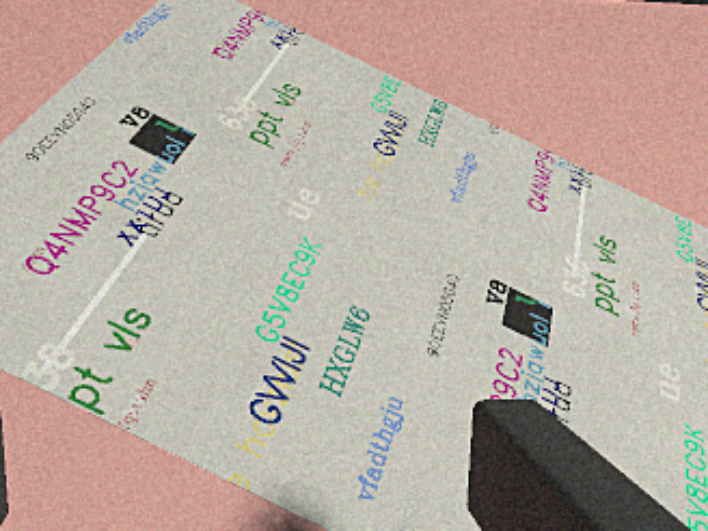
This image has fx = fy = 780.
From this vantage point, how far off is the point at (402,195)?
approximately 28.5 centimetres
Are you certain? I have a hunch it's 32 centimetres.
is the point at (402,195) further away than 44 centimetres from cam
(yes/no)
no
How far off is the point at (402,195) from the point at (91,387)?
approximately 14 centimetres
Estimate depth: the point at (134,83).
approximately 27.2 centimetres
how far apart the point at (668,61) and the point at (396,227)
approximately 26.1 centimetres
